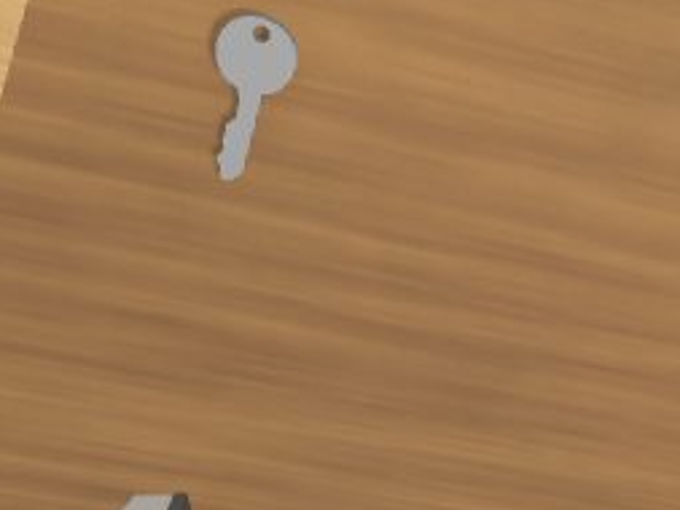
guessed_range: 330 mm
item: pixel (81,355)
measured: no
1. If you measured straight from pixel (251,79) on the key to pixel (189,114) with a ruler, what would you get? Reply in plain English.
Pixel (251,79) on the key and pixel (189,114) are 19 mm apart.
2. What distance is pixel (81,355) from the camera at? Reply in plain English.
Pixel (81,355) sits 248 mm from the camera.
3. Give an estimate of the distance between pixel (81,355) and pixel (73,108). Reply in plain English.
A string stretched from pixel (81,355) to pixel (73,108) would measure 71 mm.
